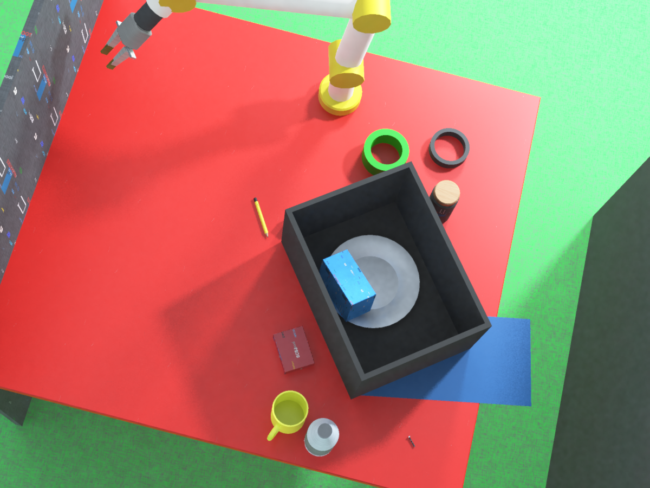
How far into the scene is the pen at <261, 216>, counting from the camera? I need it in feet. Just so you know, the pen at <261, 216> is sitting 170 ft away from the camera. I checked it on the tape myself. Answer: About 8.1 ft, going by the photo. Is 170 ft a typo?
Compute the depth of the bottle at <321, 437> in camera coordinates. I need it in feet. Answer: Close to 7.1 ft.
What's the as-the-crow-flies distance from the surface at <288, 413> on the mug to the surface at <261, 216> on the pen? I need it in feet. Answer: Somewhere around 1.5 ft.
